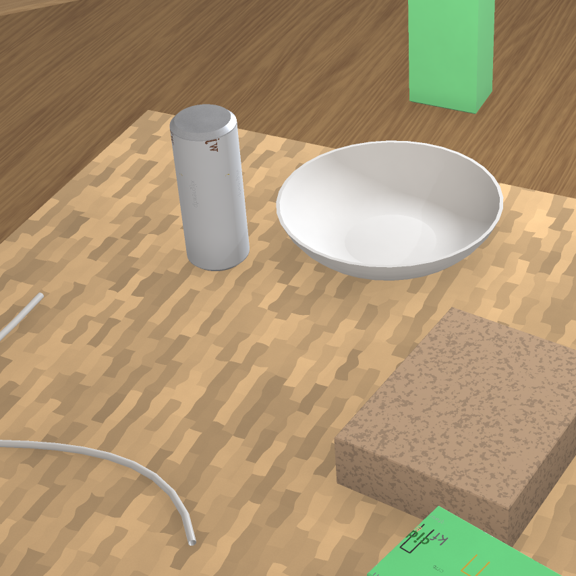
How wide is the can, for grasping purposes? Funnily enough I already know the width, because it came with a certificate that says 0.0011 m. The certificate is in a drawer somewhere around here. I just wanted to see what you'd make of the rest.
Roughly 0.052 m. The 0.0011 m figure must have the wrong number or unit.
